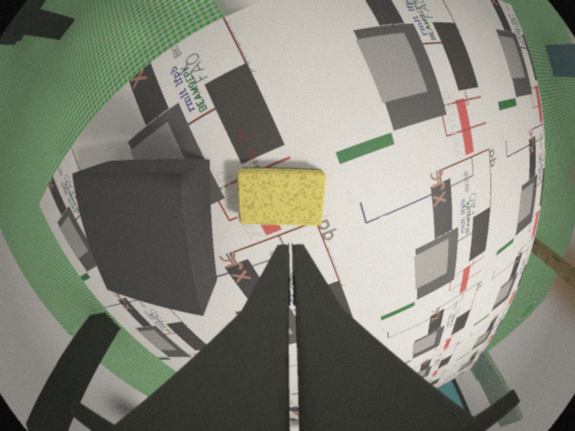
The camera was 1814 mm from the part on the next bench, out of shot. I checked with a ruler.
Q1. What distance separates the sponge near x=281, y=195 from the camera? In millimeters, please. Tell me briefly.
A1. Depth: 205mm.

